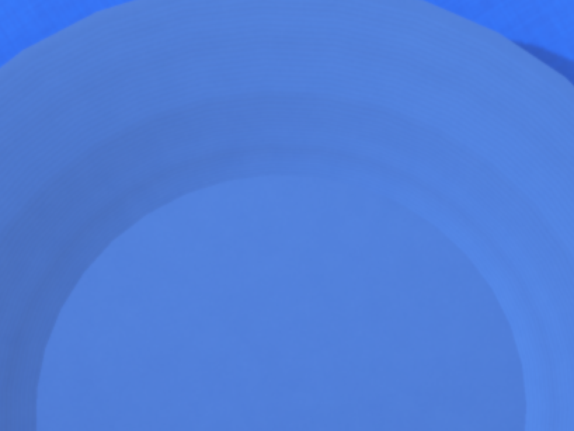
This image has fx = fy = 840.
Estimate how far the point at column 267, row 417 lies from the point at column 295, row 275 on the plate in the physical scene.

roughly 4 centimetres

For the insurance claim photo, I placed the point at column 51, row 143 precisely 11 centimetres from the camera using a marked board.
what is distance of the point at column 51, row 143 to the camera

From what you told me, 11 centimetres.

